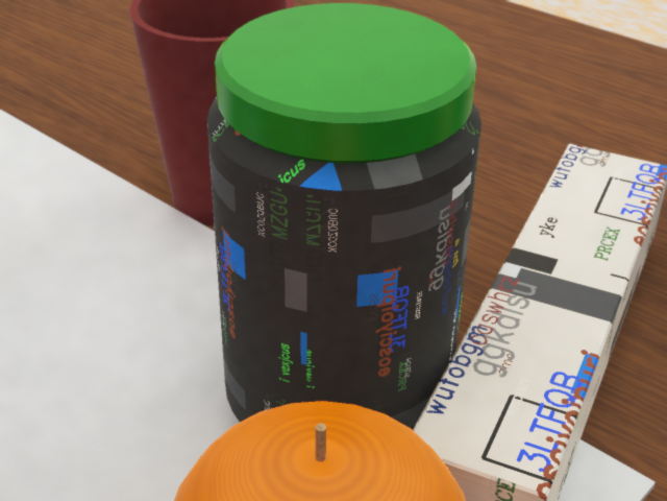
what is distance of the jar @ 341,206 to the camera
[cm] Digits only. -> 26.9
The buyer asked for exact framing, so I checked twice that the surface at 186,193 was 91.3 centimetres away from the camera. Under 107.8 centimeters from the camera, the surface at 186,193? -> Yes
